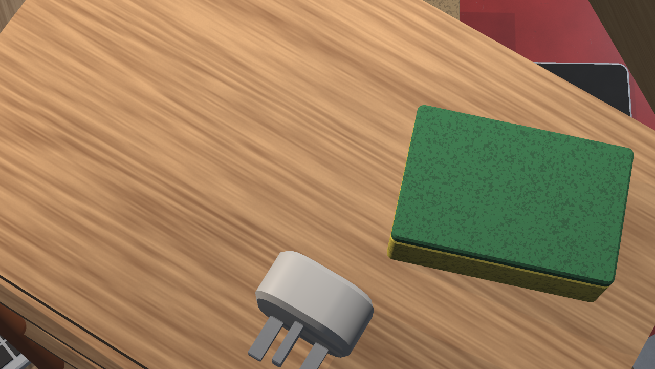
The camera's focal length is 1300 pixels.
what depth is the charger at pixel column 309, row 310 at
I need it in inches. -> 20.3 inches
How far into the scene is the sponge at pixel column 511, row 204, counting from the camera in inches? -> 21.2 inches
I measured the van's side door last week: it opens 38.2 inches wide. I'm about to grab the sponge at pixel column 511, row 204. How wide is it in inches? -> 3.7 inches
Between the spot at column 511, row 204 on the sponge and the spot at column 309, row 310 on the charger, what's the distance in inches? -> 3.8 inches
